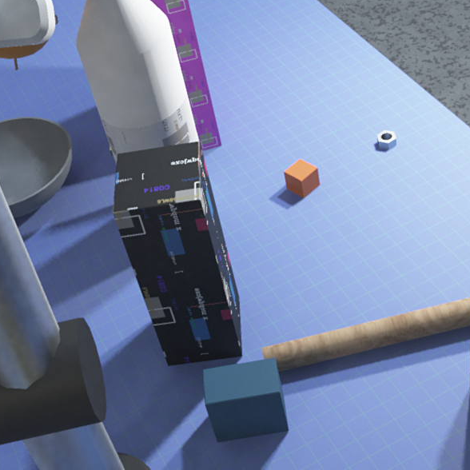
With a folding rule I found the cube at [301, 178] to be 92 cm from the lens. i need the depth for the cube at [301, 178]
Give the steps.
Depth = 92.0 cm (your figure)
So the depth is 92.0 cm.
